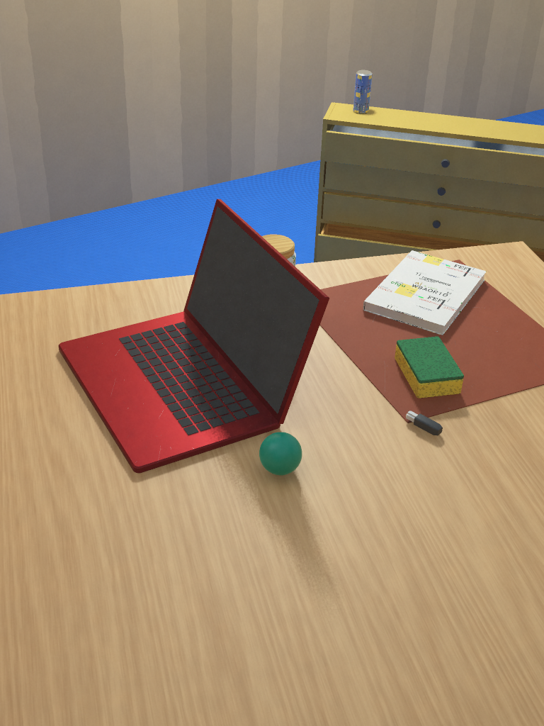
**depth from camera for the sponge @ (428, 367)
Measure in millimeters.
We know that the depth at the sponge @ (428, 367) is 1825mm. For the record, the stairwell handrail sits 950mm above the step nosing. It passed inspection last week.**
1825mm

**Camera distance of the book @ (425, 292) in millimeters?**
around 2098mm

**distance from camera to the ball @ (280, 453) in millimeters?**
around 1581mm

